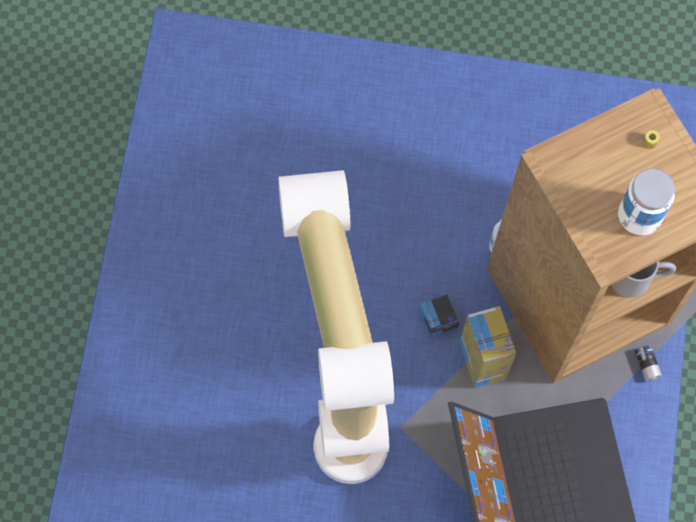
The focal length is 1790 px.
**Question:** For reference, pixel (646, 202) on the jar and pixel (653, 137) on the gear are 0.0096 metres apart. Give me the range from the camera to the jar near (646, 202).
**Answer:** 2.75 metres

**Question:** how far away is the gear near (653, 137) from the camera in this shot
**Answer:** 2.91 metres

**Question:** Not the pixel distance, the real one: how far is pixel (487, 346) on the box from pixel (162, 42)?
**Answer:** 0.93 metres

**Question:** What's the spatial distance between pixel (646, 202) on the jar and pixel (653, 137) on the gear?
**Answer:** I think there's been a mix-up: it looks like 0.2 metres, not 0.0096 metres.

